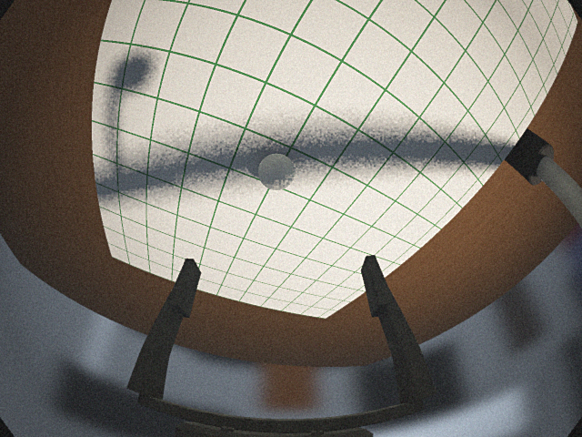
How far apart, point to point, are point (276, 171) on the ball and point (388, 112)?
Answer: 13.8 centimetres
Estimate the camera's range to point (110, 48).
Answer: 13.1 centimetres
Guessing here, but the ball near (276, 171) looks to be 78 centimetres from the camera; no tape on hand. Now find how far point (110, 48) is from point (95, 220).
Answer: 161 centimetres
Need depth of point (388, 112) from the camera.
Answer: 20.1 centimetres
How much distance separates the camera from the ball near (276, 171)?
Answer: 21.2 centimetres
